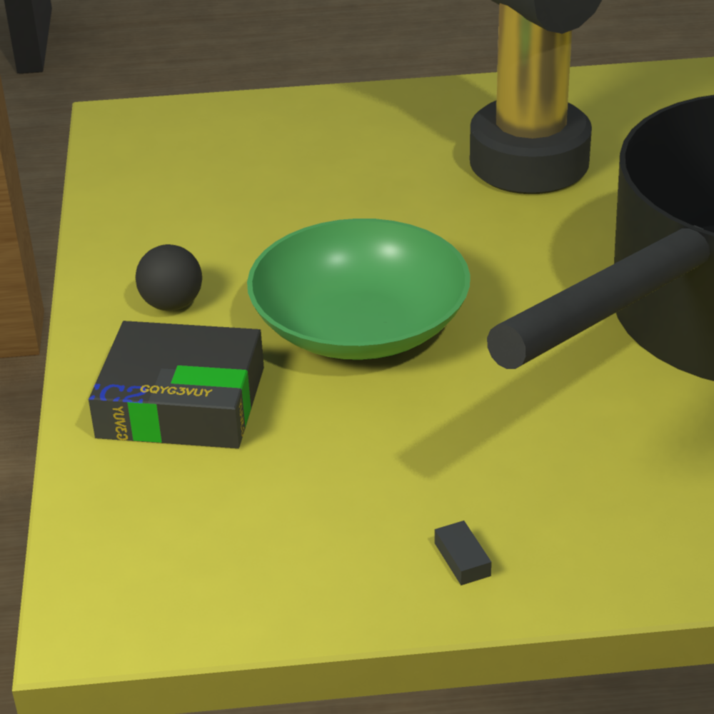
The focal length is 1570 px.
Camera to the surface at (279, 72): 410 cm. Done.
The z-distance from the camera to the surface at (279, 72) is 410 cm.
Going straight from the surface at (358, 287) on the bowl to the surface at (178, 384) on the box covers 20.3 cm.
